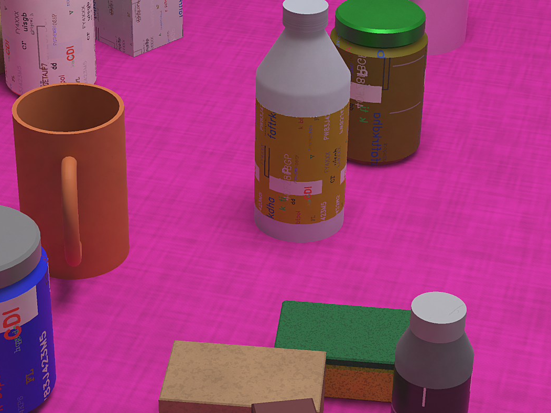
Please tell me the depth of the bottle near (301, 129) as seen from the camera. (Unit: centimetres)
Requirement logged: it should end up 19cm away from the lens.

~100.3cm.

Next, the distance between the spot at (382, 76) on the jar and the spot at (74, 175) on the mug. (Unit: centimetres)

~26.8cm.

